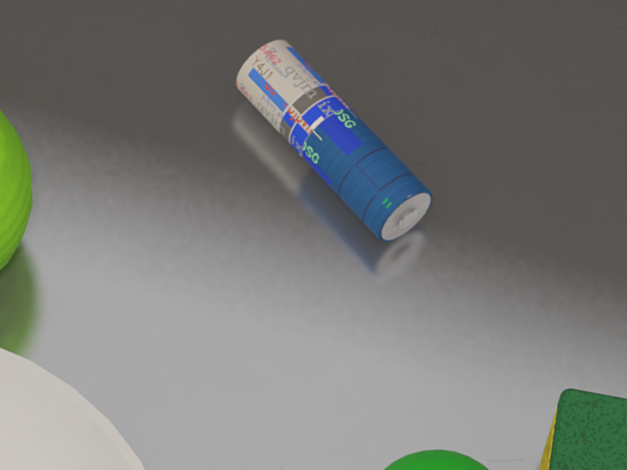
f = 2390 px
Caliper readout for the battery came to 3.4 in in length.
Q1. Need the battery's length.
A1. 3.4 in

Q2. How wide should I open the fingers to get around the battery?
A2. 1 in

